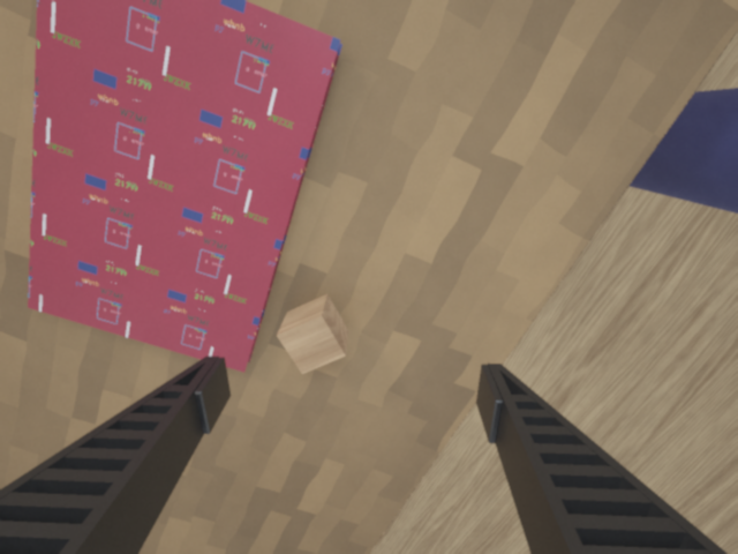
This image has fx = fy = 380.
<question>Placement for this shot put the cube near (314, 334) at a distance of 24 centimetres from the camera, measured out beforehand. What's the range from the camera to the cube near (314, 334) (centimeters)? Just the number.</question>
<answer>24</answer>
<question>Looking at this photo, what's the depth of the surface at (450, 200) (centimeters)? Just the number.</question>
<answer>24</answer>
